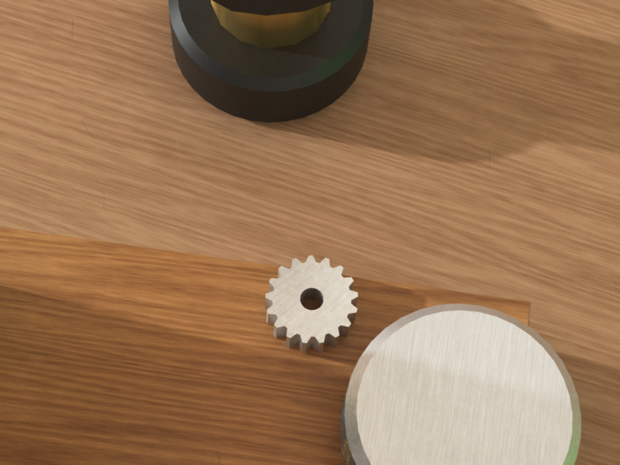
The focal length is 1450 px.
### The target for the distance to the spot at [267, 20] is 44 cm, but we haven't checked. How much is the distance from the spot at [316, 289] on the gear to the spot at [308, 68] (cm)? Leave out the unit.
8.6

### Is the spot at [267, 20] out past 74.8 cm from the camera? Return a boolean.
False

